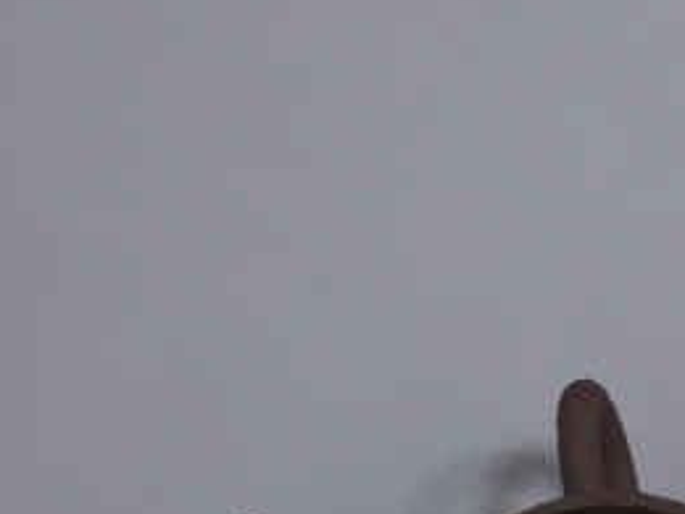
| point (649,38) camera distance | 37.2 cm |
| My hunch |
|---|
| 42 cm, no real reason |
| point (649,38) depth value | 37.2 cm |
